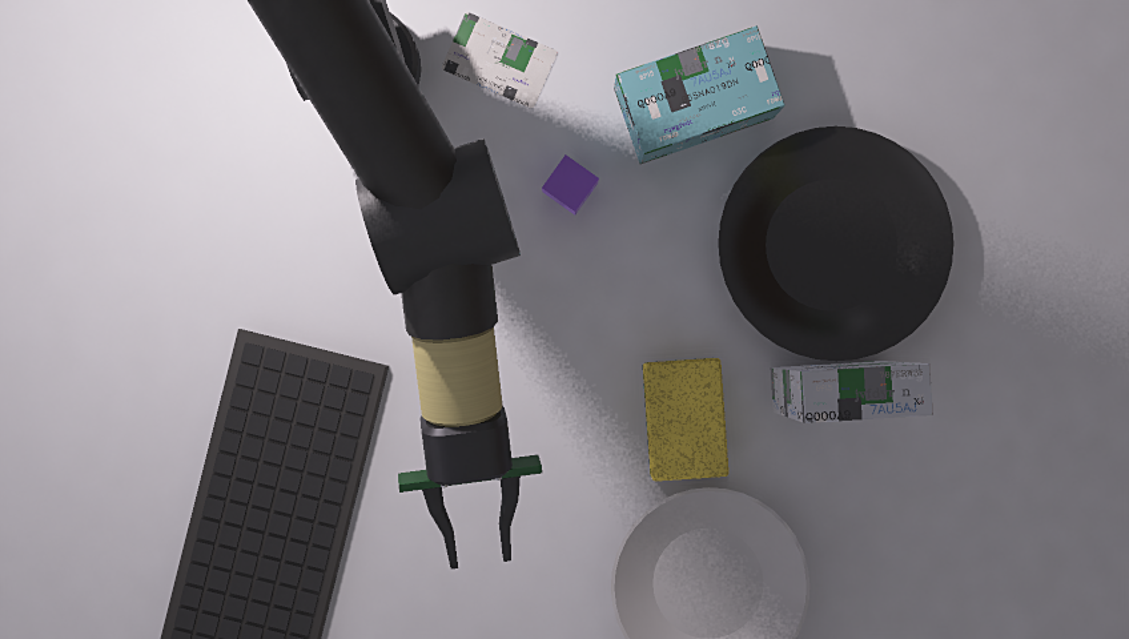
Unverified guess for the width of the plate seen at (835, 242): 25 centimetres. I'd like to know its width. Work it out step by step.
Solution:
Depth ~ 123.0 cm
Edges: (753, 161), (918, 325)
Size in pixels = sqrt((918 - 753)**2 + (325 - 161)**2) = 233 px
Focal length ~ 1480 px
Physical size = depth * size in pixels / focal length = 123.0 * 233 / 1480 = 19.4 cm
